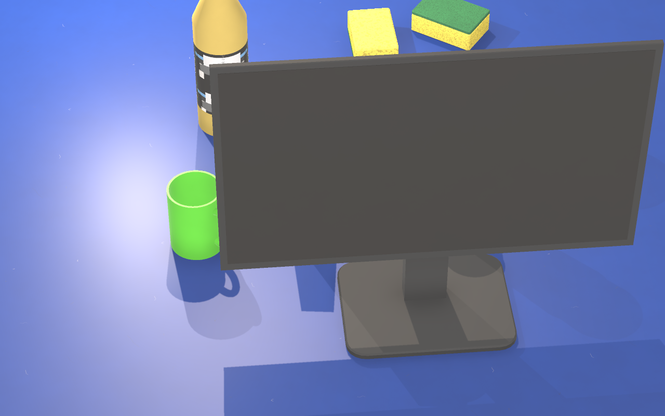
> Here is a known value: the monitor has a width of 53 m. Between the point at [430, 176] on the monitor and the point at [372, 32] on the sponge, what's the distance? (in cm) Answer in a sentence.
I'd say 58 cm.
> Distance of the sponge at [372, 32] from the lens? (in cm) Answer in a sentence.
The camera is 280 cm from the sponge at [372, 32].
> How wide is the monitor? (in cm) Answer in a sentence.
That 53 m doesn't fit this picture. I'd estimate 53 cm.
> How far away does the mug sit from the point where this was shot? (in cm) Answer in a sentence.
It's 244 cm away.
